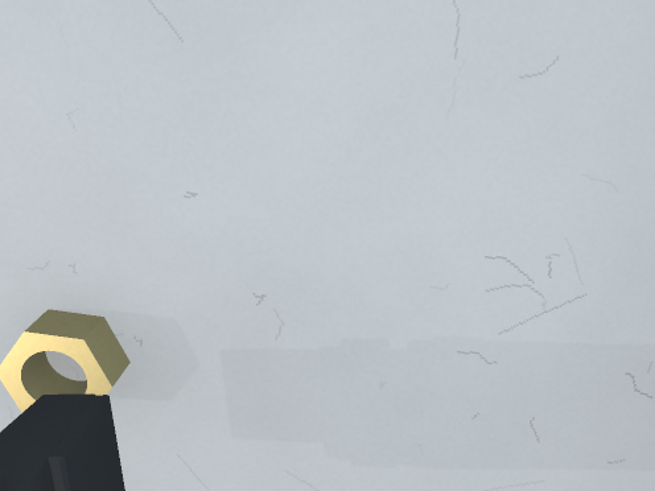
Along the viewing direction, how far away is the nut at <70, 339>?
Looks like 12.3 cm.
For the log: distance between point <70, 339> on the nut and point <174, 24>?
5.2 cm
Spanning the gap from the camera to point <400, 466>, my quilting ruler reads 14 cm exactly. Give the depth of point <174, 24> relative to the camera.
It's 11.6 cm away.
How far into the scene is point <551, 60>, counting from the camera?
That's 11.1 cm.
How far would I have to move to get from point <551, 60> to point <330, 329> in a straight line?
5.9 cm
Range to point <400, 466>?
It's 14 cm.
